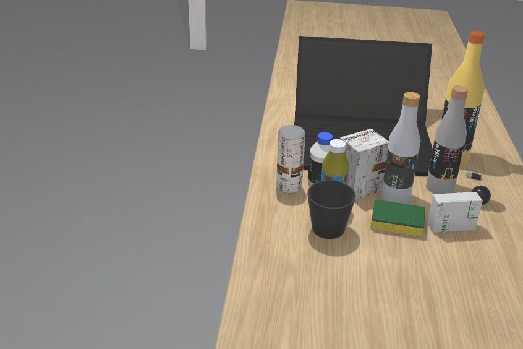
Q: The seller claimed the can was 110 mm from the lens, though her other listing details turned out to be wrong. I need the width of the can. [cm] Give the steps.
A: Depth ≈ 119.2 cm
Endpoints: (277, 158), (303, 160)
Size in the image = √((303 − 277)² + (160 − 158)²) = 26 px
Focal length ≈ 610 px
True size = depth × size in the image / focal length = 119.2 × 26 / 610 = 5.1 cm
